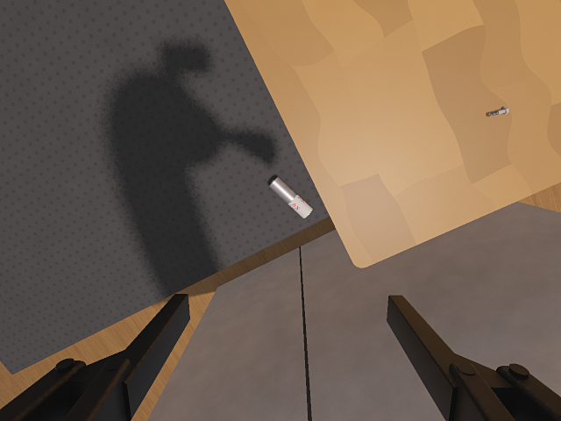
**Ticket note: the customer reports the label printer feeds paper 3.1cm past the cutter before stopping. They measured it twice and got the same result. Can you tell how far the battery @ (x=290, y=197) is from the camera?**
37.9cm

